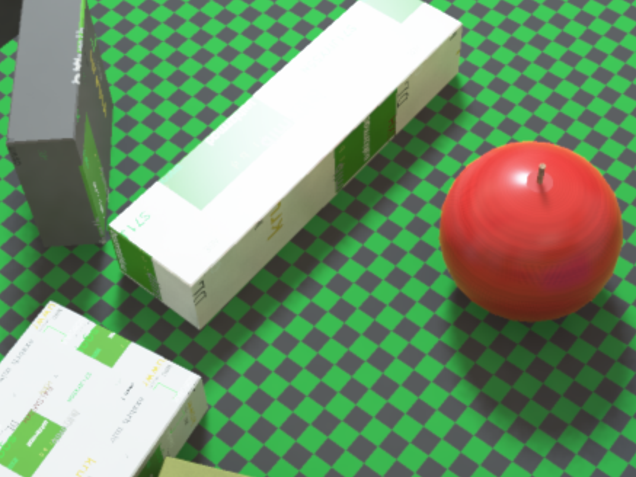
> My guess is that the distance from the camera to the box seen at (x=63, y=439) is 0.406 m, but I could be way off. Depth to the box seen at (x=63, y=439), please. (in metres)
0.477
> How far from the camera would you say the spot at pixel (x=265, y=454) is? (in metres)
0.502
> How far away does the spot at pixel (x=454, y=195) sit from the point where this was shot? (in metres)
0.506
